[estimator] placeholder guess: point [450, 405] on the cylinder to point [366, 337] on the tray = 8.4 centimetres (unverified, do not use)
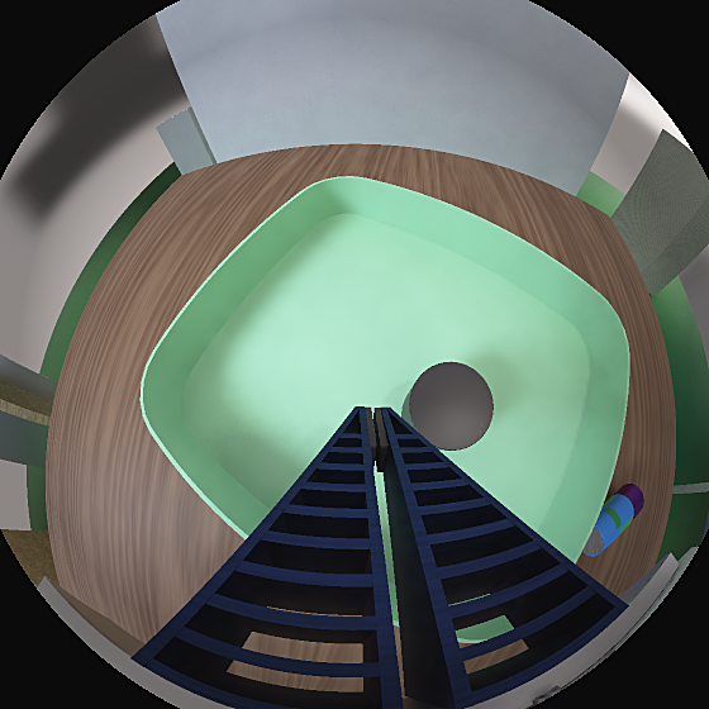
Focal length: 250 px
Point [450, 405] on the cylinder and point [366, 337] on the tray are 7.5 centimetres apart.
